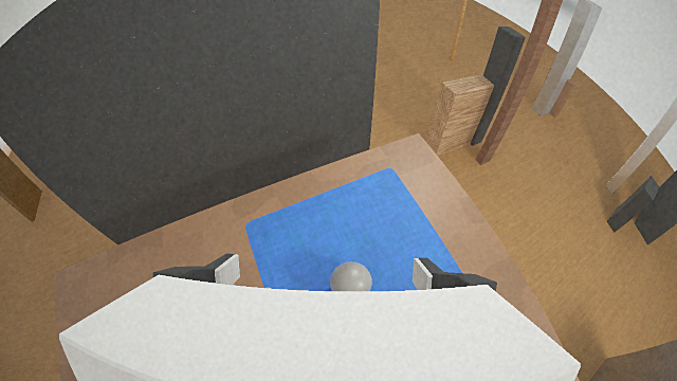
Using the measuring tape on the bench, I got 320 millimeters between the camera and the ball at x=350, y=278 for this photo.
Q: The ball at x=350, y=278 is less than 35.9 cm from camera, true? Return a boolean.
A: True
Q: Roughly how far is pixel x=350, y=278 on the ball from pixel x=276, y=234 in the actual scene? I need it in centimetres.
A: 14.8 cm.
